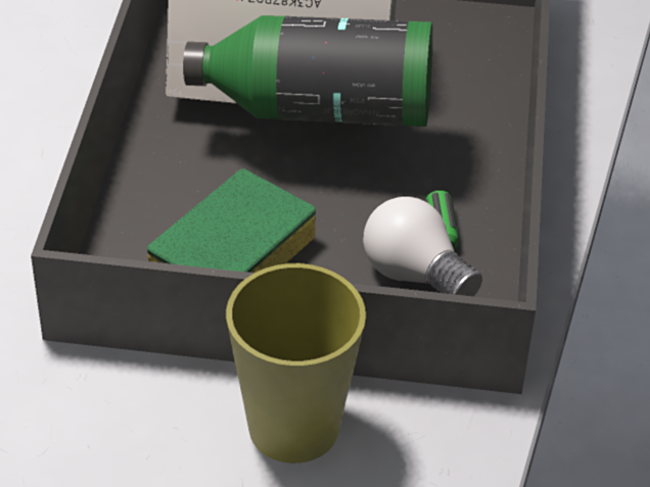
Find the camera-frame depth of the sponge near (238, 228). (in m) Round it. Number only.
1.06
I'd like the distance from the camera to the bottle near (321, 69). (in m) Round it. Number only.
1.07
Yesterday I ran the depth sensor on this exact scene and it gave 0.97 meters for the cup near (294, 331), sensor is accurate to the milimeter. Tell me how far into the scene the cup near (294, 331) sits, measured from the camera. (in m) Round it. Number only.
0.97
